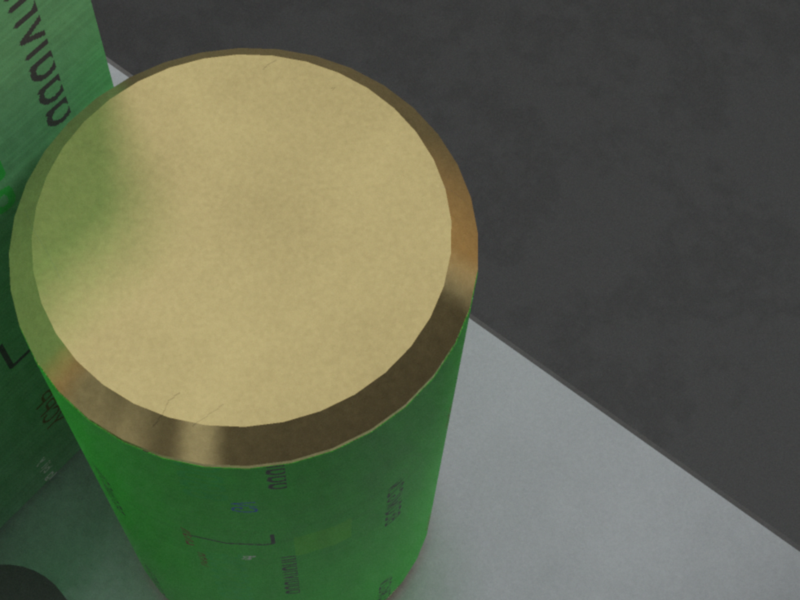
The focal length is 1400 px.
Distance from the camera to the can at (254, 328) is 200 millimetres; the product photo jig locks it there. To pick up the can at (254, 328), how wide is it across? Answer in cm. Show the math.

Depth ≈ 20.0 cm (your figure)
Endpoints: (75, 437), (476, 228)
Span in the image = √((476 − 75)² + (437 − 228)²) = 452 px
True span = depth × span in the image ÷ focal length = 20.0 × 452 ÷ 1400 = 6.5 cm
